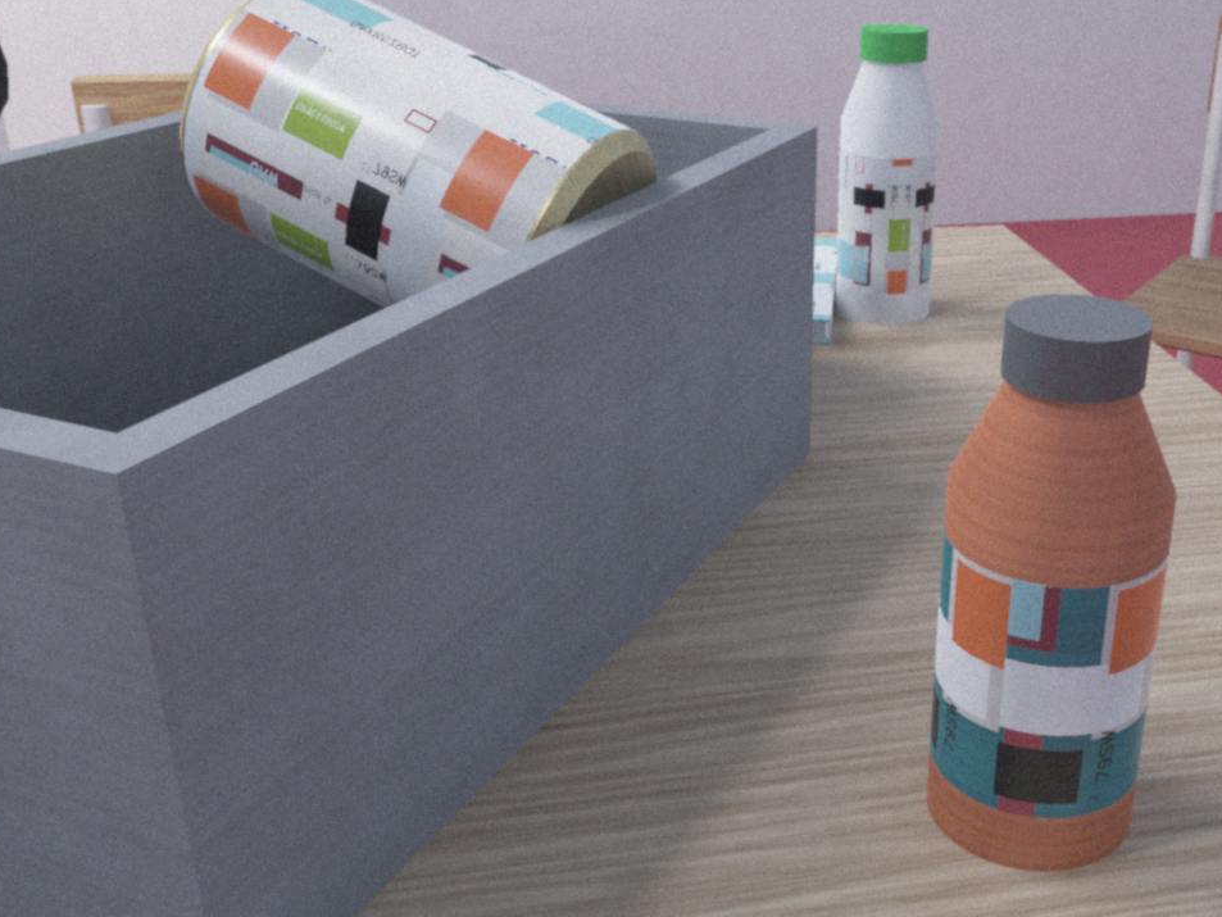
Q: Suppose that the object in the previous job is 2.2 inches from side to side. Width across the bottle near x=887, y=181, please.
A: 1.7 inches
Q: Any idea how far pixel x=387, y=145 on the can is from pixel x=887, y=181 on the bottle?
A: 12.2 inches
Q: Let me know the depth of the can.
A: 14.1 inches
